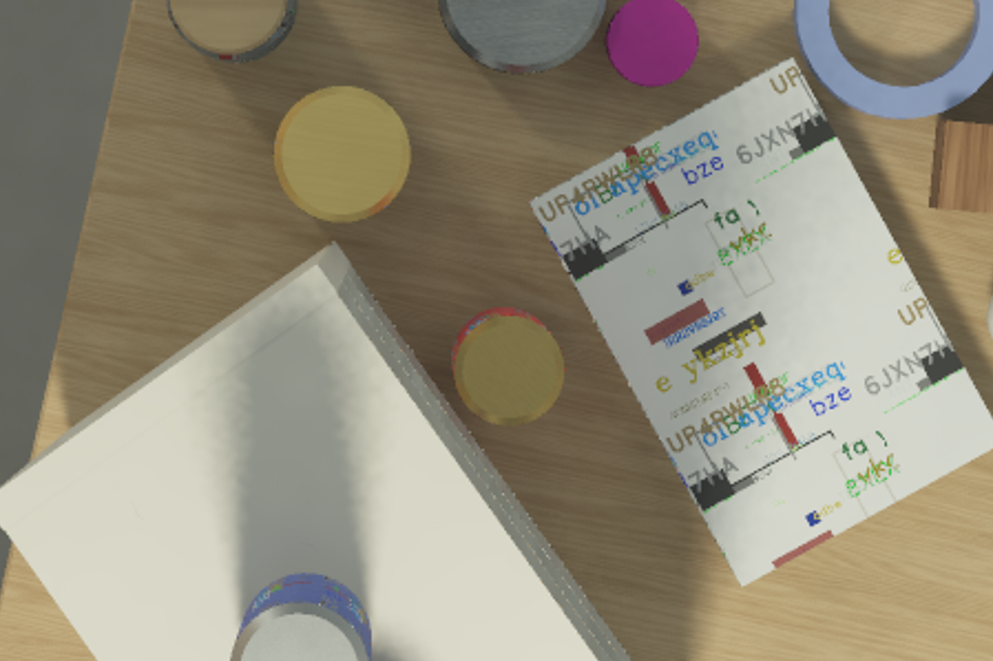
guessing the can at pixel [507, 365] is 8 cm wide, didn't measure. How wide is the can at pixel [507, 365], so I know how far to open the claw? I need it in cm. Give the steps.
Depth ≈ 233.8 cm
Endpoints: (452, 366), (562, 366)
Span in the image = 562 − 452 = 110 px
Focal length ≈ 4880 px
Real span = depth × span in the image ÷ focal length = 233.8 × 110 ÷ 4880 = 5.3 cm
